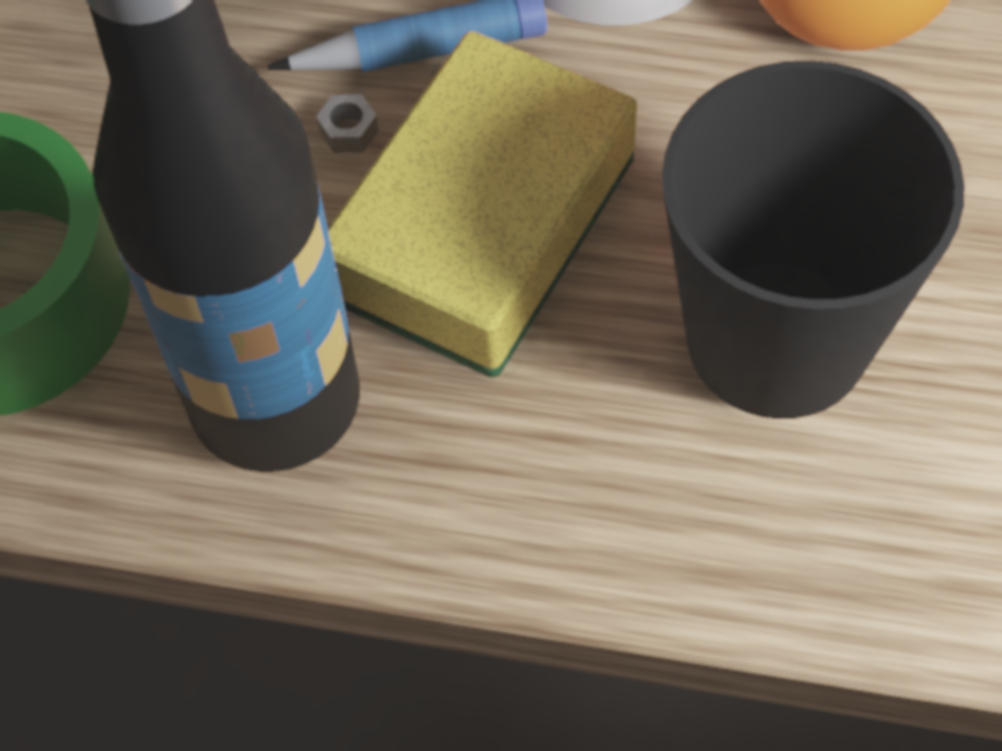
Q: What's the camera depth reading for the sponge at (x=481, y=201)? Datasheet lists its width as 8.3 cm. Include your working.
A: Physical size = 8.3 cm (given)
Edges: (391, 142), (573, 255)
Size in the image = sqrt((573 - 391)^2 + (255 - 142)^2) = 214 px
Focal length ≈ 1750 px
Depth = focal length * physical size / size in the image = 1750 * 8.3 / 214 = 67.9 cm
